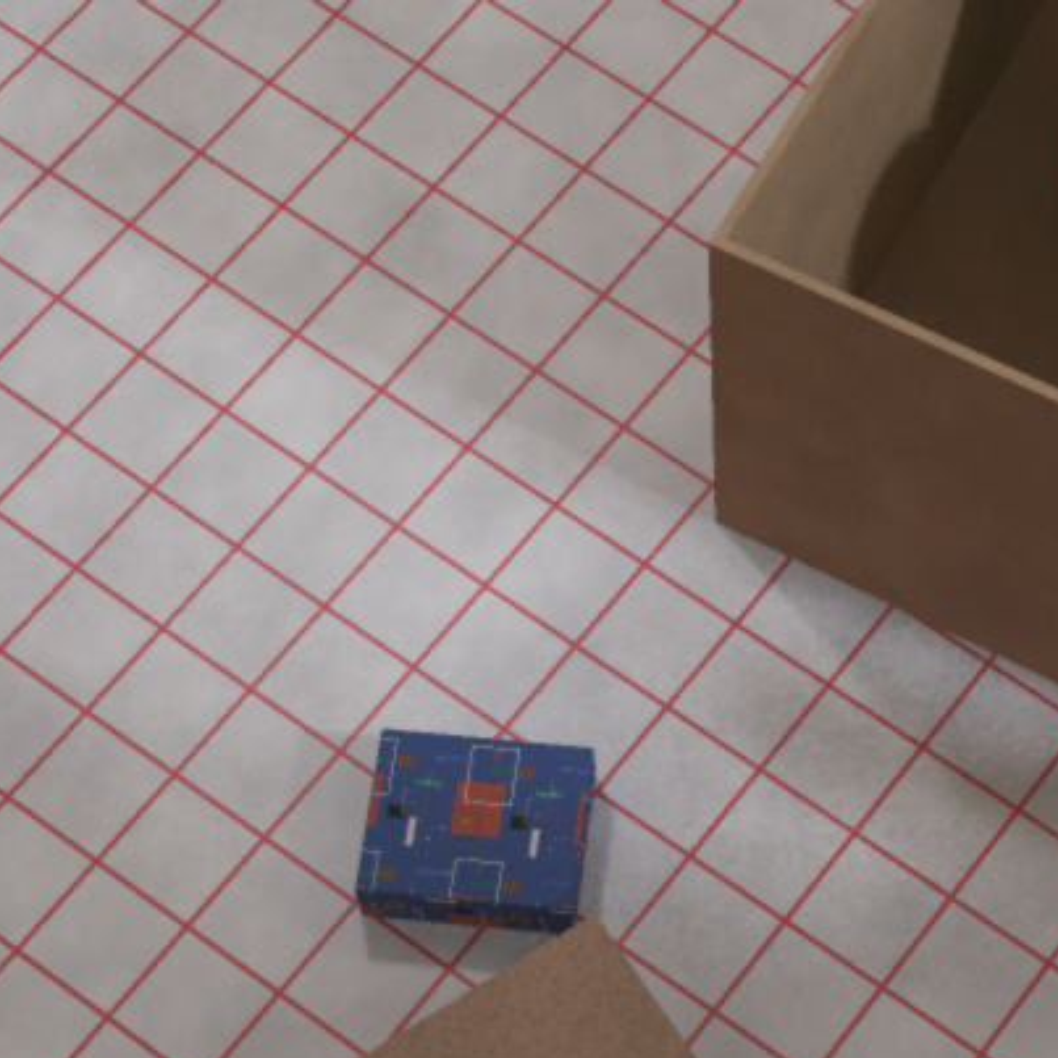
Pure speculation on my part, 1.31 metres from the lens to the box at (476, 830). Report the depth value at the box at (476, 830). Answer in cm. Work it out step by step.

True span ≈ 8.9 cm
Edge pixels: (369, 821), (586, 842)
Span in pixels = sqrt((586 - 369)^2 + (842 - 821)^2) = 218 px
Focal length ≈ 3430 px
Depth = focal length * true span / span in pixels = 3430 * 8.9 / 218 = 140.0 cm
